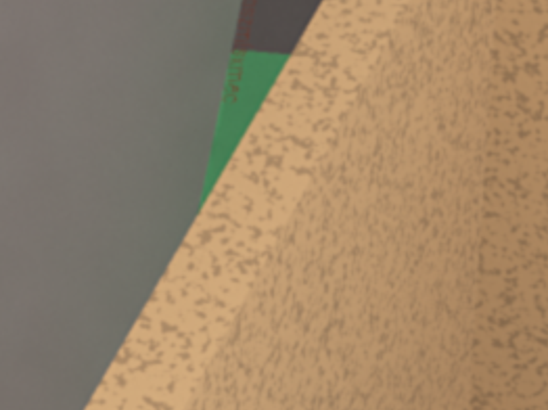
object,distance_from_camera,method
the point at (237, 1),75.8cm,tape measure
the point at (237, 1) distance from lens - 75.8cm
